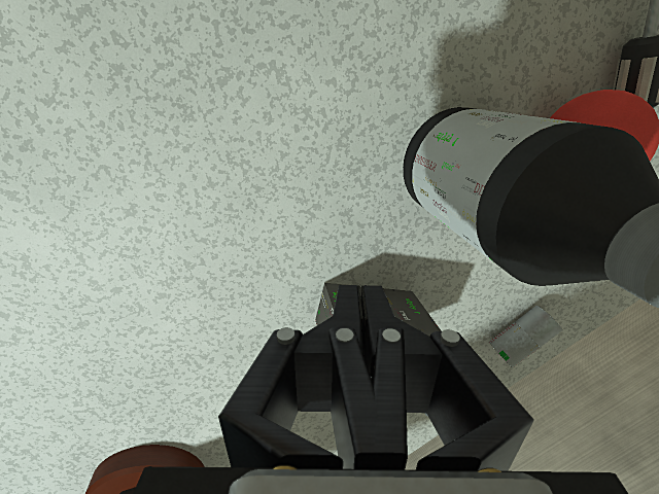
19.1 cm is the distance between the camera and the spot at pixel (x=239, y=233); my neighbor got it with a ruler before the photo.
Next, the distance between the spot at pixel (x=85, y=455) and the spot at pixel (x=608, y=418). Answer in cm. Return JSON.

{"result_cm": 58.5}

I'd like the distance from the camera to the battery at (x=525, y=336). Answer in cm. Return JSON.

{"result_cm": 24.4}

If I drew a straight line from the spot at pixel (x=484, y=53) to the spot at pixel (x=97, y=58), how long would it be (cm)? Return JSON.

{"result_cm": 17.9}

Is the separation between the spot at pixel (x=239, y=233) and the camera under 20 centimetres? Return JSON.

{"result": true}

